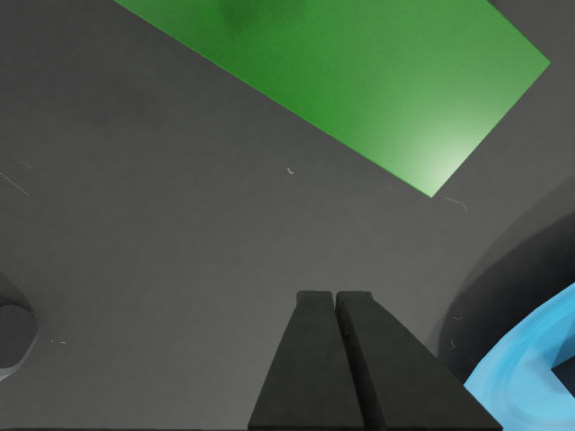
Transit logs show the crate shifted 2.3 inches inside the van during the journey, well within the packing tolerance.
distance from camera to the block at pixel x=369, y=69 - 4 inches
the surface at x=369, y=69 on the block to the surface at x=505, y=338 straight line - 6.1 inches
